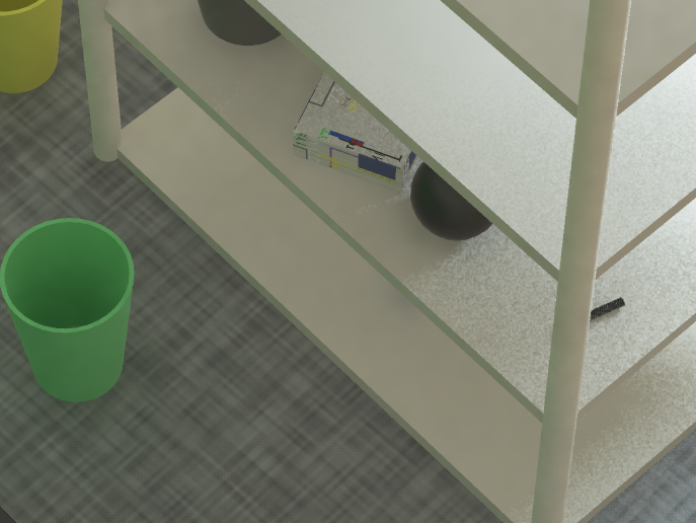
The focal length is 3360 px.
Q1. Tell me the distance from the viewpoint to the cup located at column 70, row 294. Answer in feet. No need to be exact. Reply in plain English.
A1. The range from the camera to the cup located at column 70, row 294 is 7 feet.

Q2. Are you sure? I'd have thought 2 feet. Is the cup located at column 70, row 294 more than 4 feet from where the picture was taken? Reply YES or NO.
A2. YES

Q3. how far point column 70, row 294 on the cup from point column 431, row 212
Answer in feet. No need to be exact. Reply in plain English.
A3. Measured in 3D, the distance from point column 70, row 294 on the cup to point column 431, row 212 is 1 foot.

